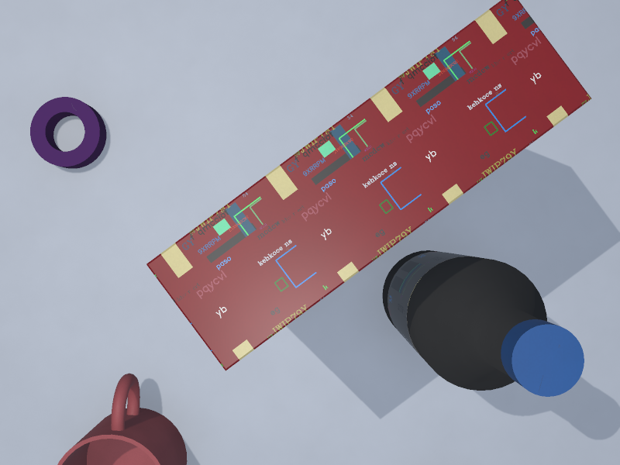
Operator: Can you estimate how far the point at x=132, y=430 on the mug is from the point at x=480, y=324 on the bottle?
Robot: It comes to 30 cm.
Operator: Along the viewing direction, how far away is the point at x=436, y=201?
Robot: 31.5 cm or so.
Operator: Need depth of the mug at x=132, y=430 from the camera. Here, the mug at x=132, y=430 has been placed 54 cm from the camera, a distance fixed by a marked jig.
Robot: According to the information above, 54 cm.
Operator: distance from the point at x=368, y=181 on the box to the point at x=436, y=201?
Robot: It comes to 3.2 cm.
